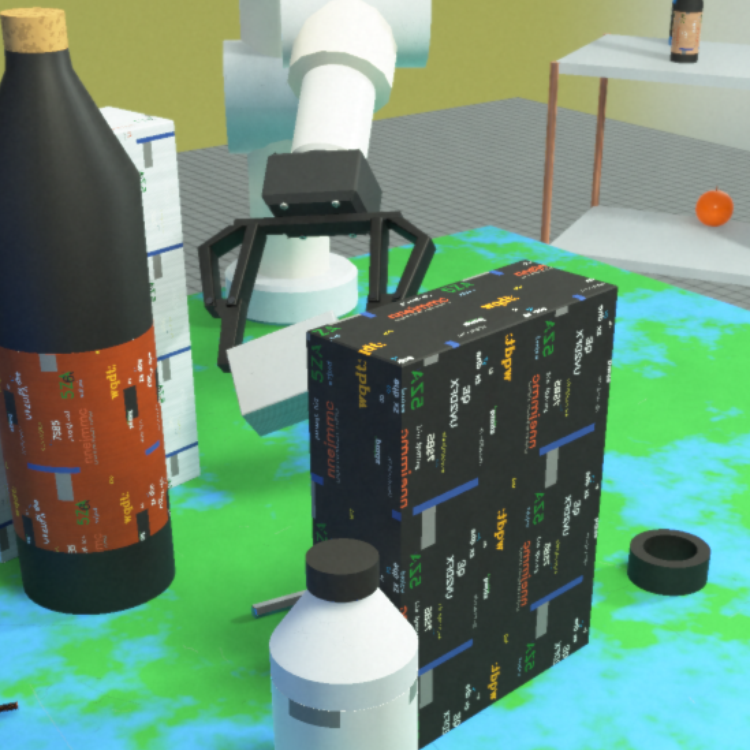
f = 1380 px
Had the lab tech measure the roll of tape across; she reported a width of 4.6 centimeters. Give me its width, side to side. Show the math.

Actual size ≈ 4.6 cm, as given
There's nothing to calculate: the width is 4.6 cm.
